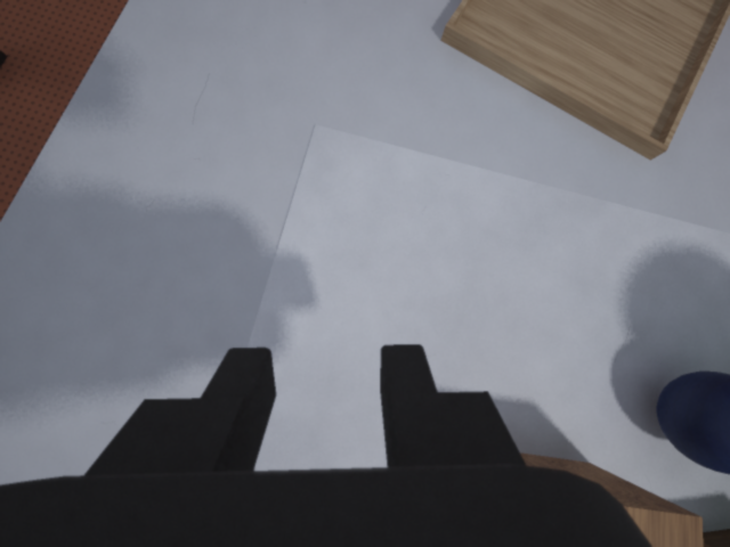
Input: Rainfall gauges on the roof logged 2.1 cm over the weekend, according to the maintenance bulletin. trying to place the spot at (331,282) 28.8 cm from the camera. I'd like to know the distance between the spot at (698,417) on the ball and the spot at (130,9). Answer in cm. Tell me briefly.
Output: About 34.9 cm apart.
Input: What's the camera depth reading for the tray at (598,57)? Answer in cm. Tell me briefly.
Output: About 21.7 cm from the camera.
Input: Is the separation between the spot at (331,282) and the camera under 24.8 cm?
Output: Yes
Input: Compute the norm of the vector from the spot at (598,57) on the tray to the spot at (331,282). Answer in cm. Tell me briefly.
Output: Estimated: 20.9 cm.
